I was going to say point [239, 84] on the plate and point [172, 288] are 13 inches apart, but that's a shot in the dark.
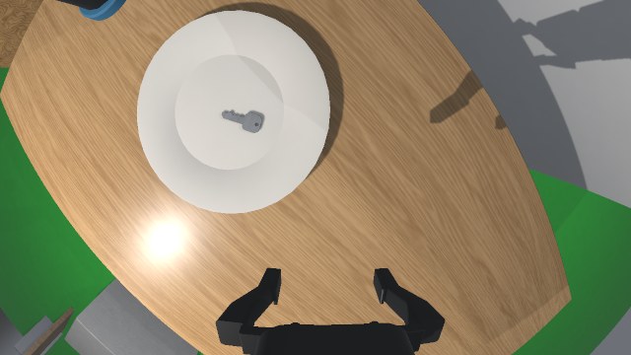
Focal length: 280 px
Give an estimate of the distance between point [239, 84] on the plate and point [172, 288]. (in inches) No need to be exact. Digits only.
11
